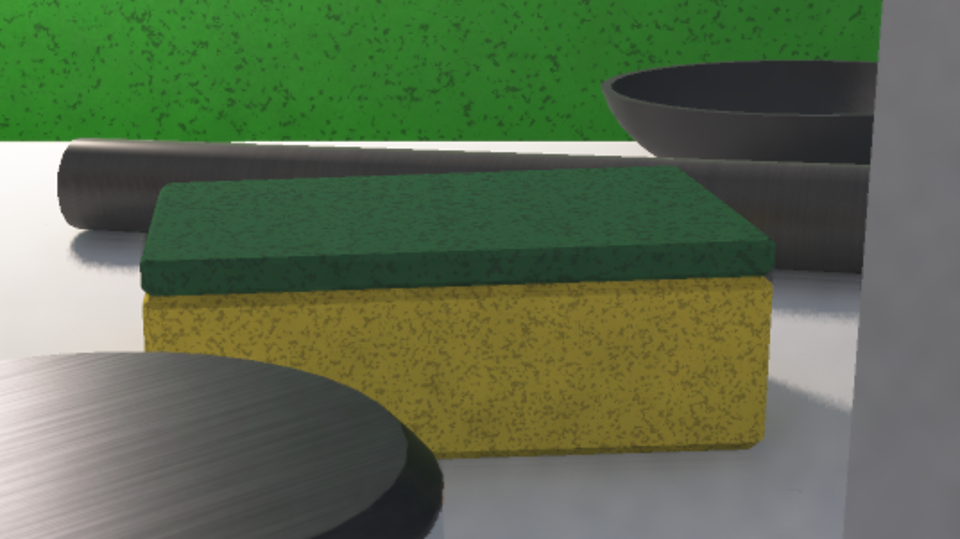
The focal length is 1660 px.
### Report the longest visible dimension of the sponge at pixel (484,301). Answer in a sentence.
The true length of the sponge at pixel (484,301), not its pixel size, is 4 inches.

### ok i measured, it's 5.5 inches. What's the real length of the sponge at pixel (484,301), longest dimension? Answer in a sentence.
The overall length of the sponge at pixel (484,301) works out to 5.5 inches.

